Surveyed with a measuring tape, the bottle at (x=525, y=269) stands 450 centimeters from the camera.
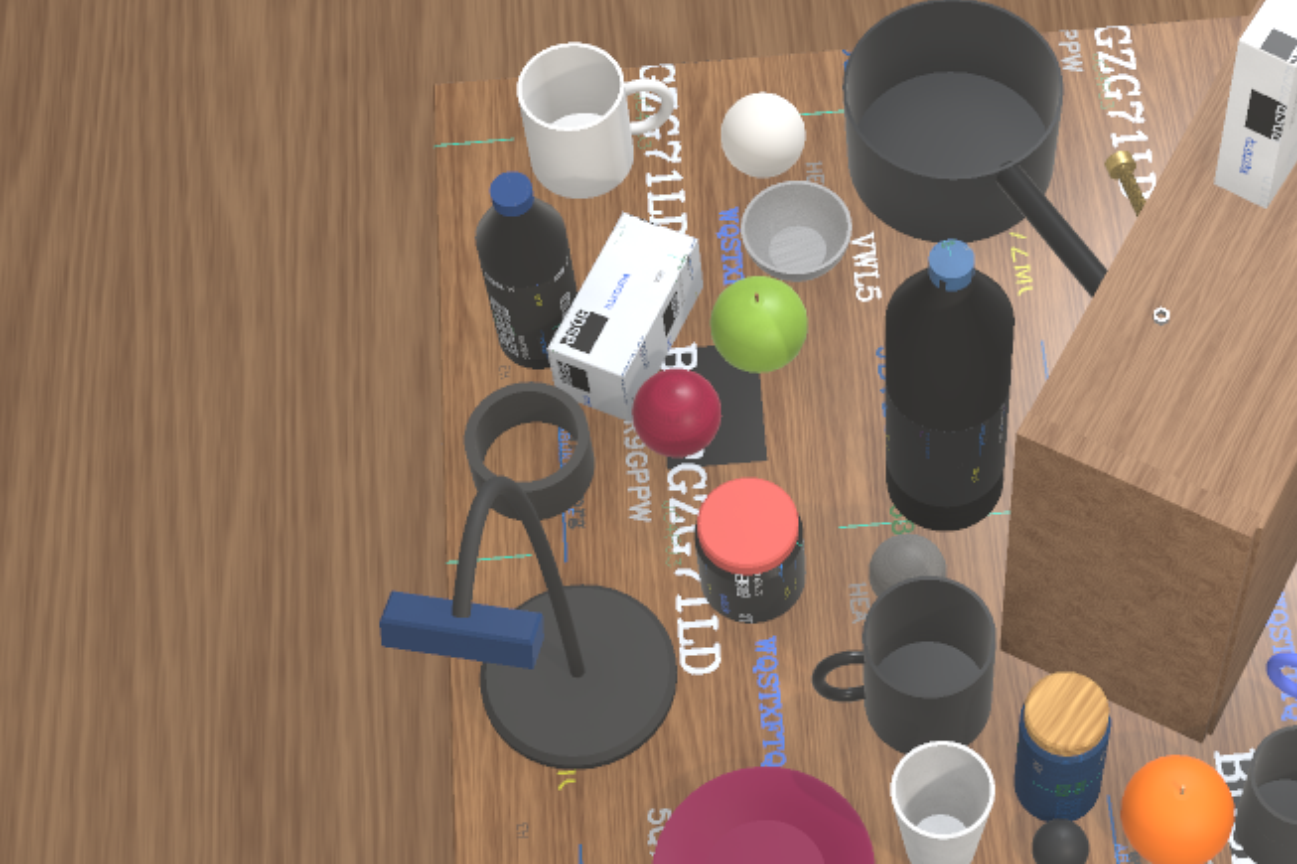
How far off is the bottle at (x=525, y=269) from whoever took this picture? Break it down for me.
Depth ~ 450.0 cm (from the question)
So the depth is 450.0 cm.
